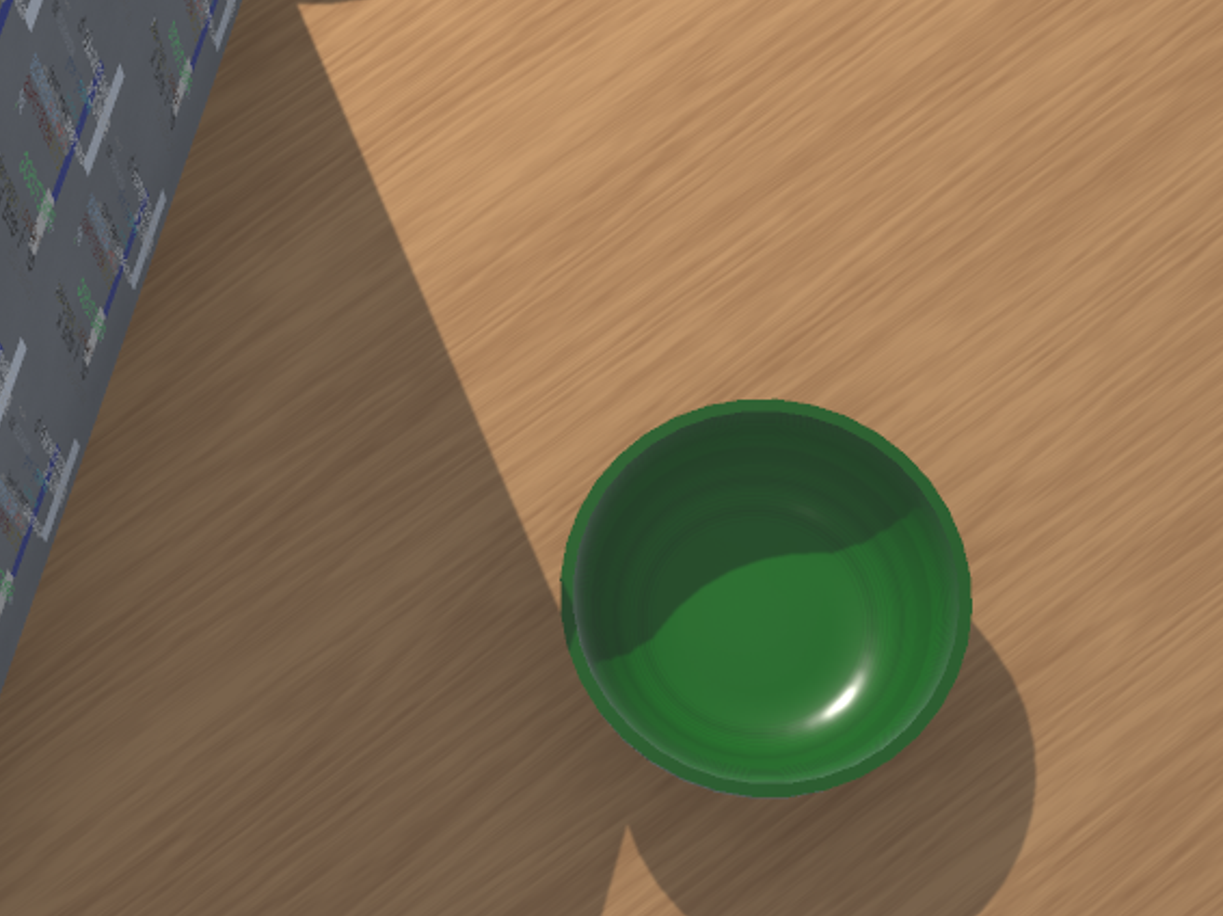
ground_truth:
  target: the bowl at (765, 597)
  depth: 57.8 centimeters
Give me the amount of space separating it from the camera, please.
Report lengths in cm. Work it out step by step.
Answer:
Depth = 57.8 cm (as stated)
Answer: 57.8 cm
